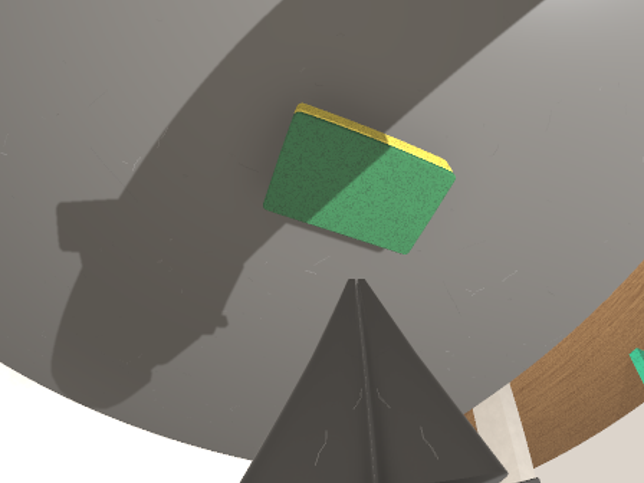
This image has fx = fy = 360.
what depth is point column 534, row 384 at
198.4 centimeters.
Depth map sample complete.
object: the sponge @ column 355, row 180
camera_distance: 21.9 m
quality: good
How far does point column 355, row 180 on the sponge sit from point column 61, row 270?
33.4 centimeters.
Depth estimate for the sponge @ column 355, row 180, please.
21.9 m can't be right. It looks like about 21.9 centimeters.
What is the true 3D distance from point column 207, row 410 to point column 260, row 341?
23 centimeters.
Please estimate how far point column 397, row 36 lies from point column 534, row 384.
252.8 centimeters.
